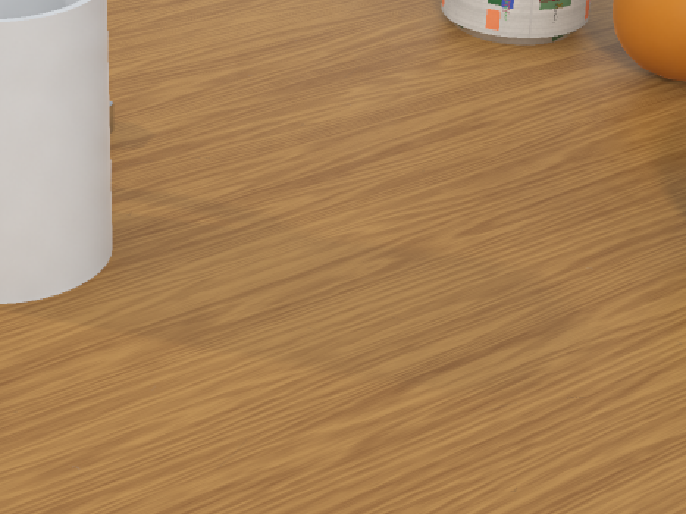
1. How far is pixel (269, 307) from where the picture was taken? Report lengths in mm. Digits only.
668
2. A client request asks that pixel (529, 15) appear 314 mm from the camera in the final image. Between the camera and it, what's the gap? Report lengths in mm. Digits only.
892
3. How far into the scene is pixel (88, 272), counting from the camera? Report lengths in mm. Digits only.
679
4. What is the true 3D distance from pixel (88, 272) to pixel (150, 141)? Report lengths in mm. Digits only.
124
